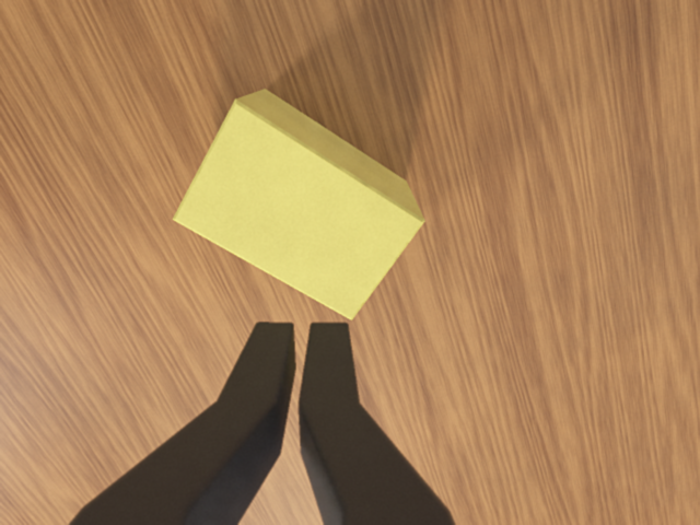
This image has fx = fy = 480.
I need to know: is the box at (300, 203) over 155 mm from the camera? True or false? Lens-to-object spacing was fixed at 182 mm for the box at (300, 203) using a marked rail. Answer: True
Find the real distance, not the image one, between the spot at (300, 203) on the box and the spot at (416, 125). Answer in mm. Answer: Approximately 87 mm
